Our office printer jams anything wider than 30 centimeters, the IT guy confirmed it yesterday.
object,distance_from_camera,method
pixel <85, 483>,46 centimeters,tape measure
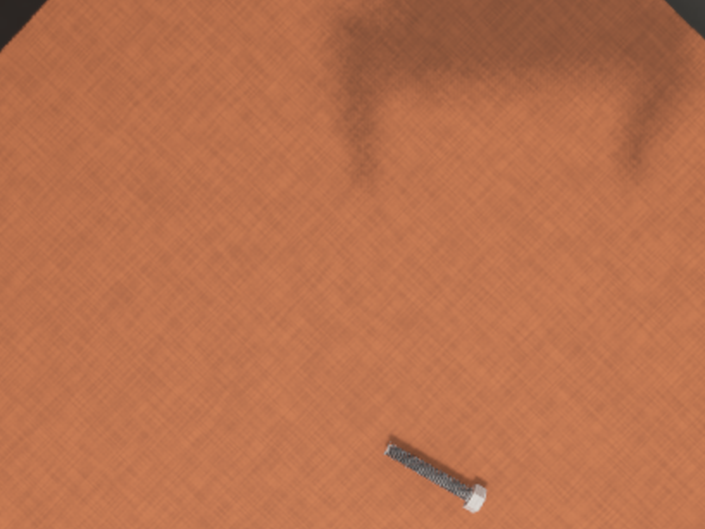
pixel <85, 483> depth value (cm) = 46
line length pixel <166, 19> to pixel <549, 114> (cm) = 23
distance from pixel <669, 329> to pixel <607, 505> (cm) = 11
